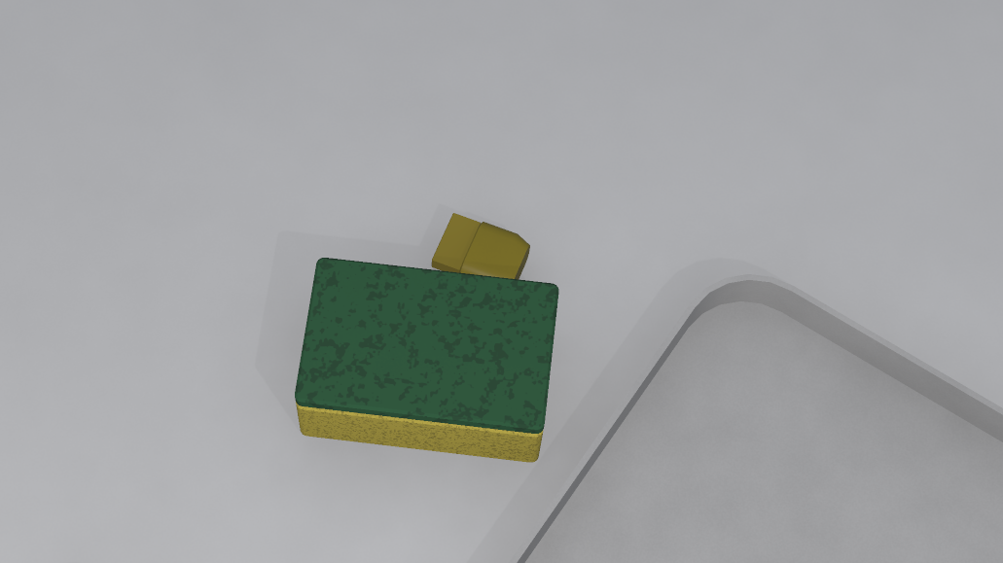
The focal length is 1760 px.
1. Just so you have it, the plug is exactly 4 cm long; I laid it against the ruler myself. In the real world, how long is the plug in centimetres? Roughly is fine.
4 cm
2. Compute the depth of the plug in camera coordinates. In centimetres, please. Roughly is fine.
79 cm
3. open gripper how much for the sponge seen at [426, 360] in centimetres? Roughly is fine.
10 cm
